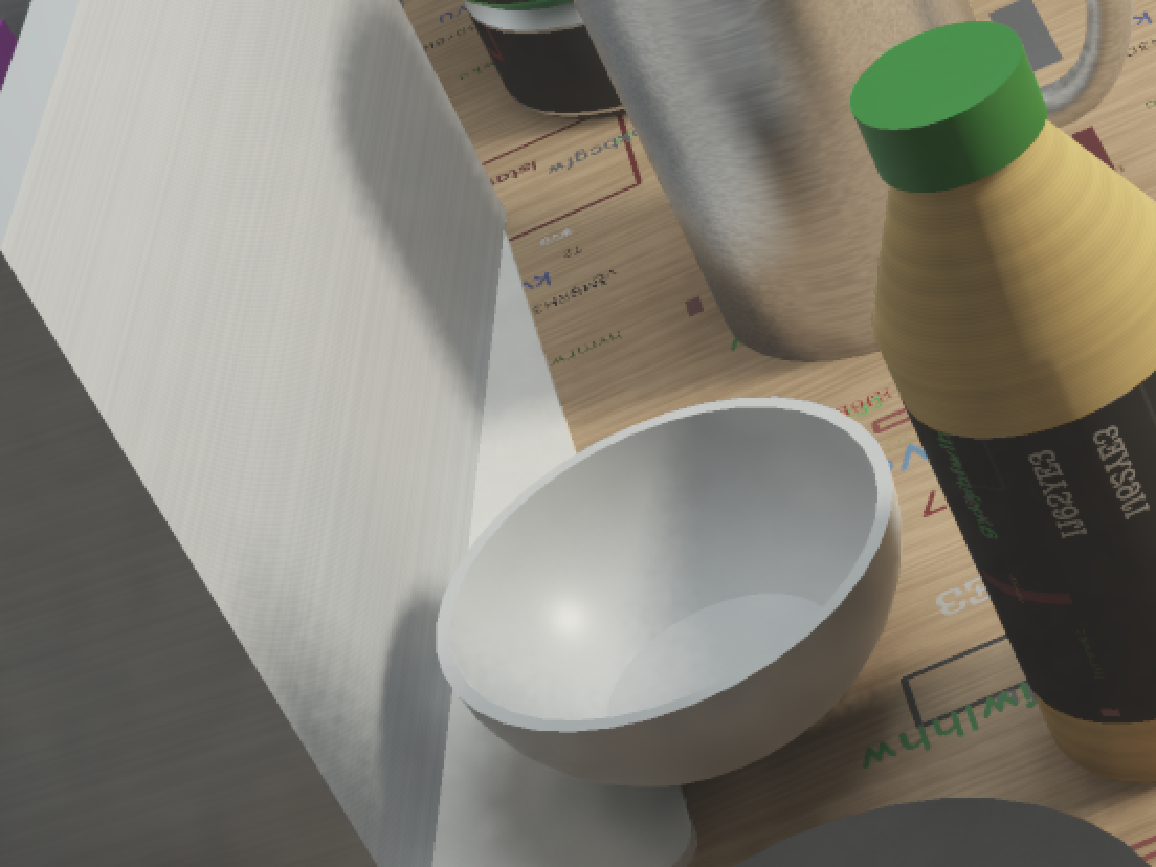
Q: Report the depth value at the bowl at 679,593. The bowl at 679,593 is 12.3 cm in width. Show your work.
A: Real size ≈ 12.3 cm (given)
Edges: (468, 705), (895, 492)
Size in the image = √((895 - 468)² + (705 - 492)²) = 477 px
Focal length ≈ 3560 px
Depth = focal length · real size / size in the image = 3560 · 12.3 / 477 = 91.8 cm
